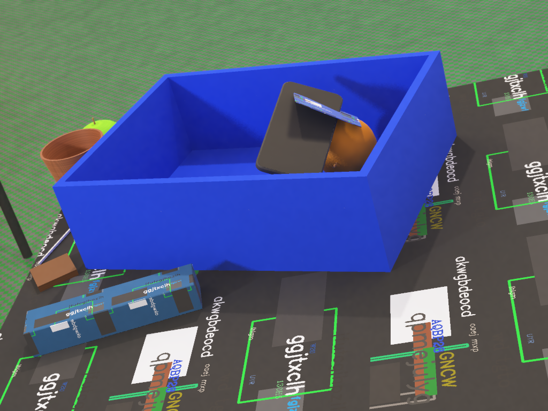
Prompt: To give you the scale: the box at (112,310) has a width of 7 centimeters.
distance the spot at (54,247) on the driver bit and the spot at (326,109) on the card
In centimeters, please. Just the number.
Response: 52

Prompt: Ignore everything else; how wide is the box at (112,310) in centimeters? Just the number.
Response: 7

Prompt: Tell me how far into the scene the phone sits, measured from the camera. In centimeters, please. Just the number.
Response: 166

